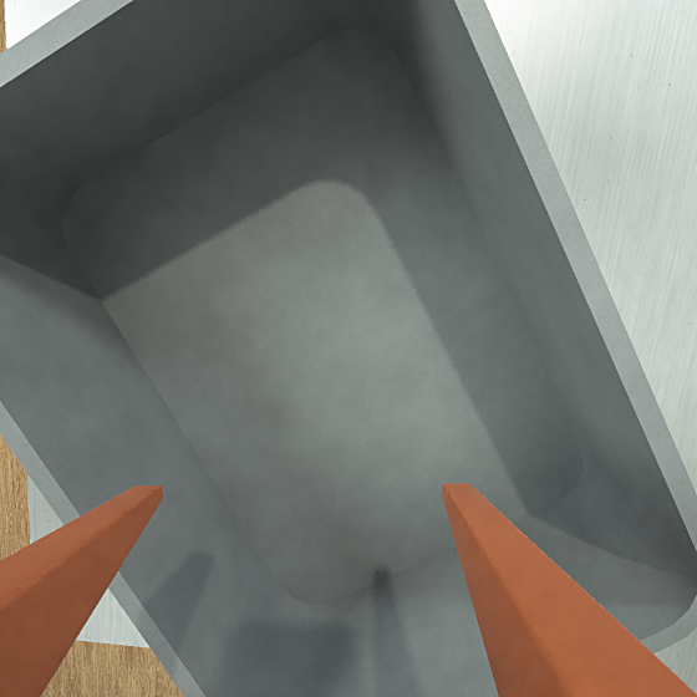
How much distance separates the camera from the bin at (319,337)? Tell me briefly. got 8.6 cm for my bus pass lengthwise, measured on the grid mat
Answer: Seen from the camera, the bin at (319,337) lies at a depth of 23.2 cm.
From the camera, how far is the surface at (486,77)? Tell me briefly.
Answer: The distance between the lens and the surface at (486,77) is 13 cm.
